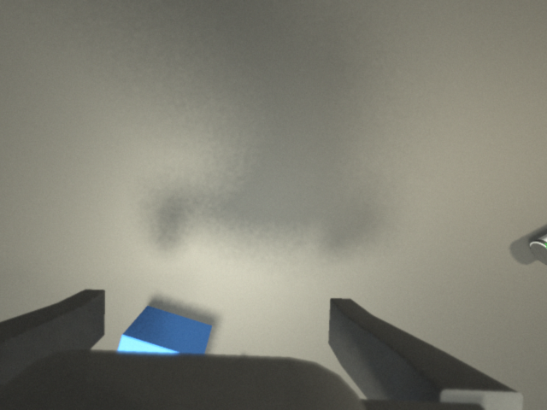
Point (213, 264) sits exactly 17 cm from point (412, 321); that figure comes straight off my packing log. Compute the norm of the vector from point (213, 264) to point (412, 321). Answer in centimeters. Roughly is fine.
17 cm.

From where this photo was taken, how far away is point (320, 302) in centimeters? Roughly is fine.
Approx. 28 cm.

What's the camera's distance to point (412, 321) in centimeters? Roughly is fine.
Approx. 29 cm.

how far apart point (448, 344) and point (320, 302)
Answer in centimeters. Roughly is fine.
Approx. 11 cm.

